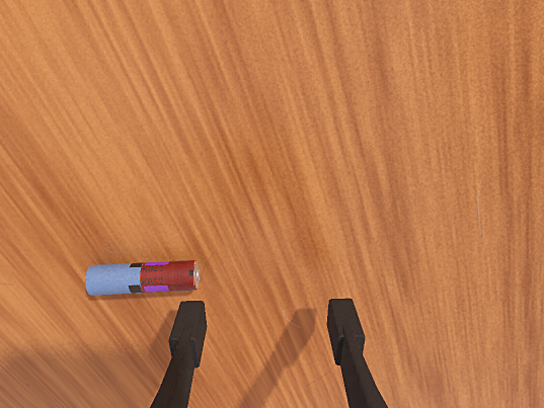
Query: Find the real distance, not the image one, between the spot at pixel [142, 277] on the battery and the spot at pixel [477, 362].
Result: 0.207 m
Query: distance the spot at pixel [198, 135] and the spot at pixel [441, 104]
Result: 0.101 m
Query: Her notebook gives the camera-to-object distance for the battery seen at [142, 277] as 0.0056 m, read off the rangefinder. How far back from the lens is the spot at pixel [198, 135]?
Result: 0.15 m
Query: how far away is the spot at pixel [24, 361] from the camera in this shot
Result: 0.2 m
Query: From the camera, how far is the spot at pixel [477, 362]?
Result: 0.221 m
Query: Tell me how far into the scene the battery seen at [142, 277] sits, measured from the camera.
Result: Roughly 0.163 m. The 0.0056 m figure must have the wrong number or unit.
